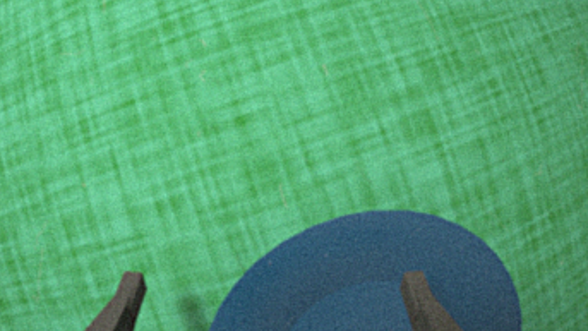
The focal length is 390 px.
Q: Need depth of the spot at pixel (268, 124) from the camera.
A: About 7.6 inches
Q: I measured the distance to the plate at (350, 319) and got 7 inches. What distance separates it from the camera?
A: 7 inches
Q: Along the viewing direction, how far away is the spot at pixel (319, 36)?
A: About 7.3 inches
